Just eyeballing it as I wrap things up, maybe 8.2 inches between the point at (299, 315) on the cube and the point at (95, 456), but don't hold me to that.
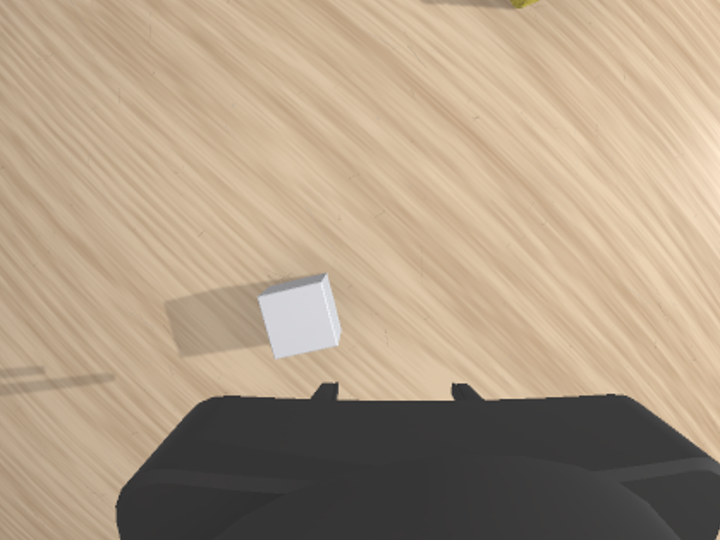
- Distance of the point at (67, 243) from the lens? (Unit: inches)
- Somewhere near 9.8 inches.
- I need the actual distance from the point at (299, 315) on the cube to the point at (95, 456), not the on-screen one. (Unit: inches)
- I get 6.9 inches.
